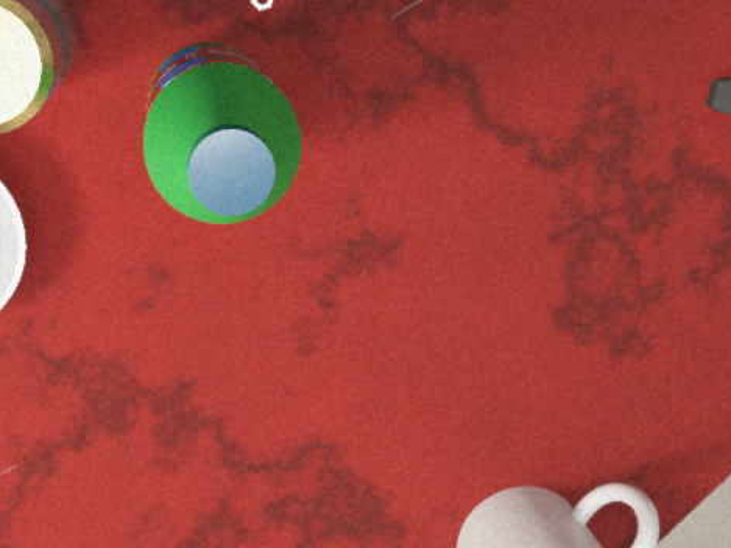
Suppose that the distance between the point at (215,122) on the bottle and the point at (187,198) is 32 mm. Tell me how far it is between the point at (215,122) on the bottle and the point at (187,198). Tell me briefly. That's given as 32 mm.
